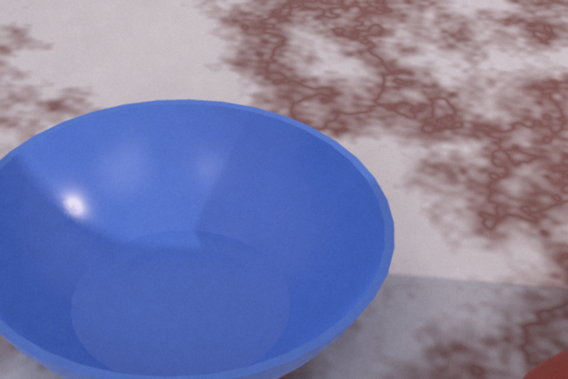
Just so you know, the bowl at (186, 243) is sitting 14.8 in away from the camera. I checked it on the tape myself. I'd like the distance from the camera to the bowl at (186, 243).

14.8 in.

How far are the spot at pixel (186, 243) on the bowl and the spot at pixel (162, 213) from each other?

Roughly 0.6 in.

